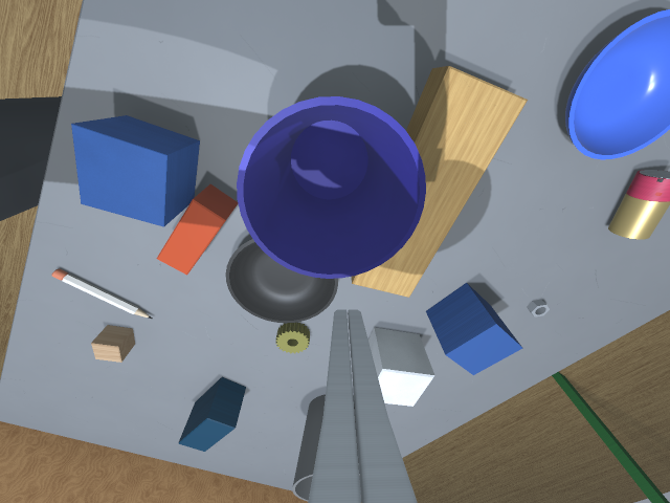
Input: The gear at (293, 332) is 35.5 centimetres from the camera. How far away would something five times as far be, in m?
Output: 1.775 m
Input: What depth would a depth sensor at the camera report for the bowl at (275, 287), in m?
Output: approximately 0.33 m
